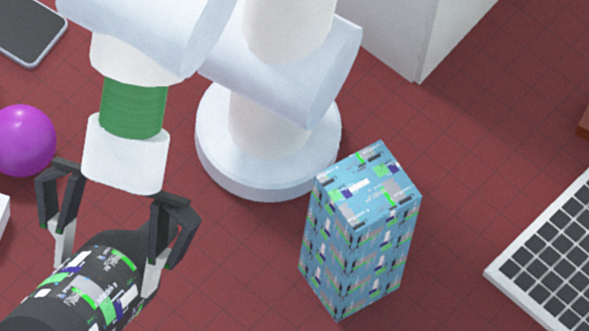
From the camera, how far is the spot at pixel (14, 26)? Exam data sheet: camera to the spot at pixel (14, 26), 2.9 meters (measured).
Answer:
2.9 meters
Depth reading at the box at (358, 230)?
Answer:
2.61 meters
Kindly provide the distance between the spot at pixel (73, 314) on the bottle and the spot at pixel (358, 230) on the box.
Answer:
0.34 meters
